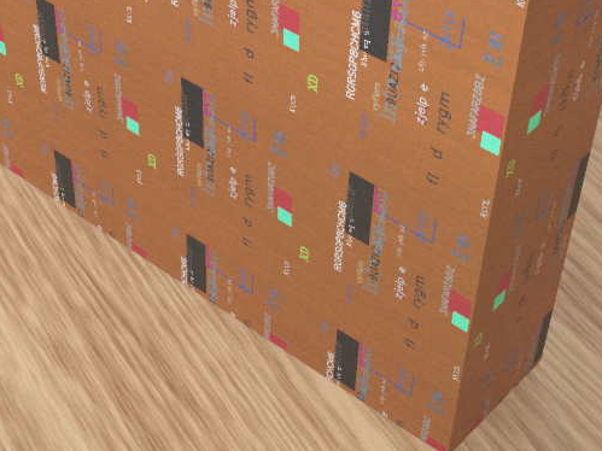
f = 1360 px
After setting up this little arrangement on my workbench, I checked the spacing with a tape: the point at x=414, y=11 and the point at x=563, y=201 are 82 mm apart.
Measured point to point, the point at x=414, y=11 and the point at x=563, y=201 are 82 mm apart.
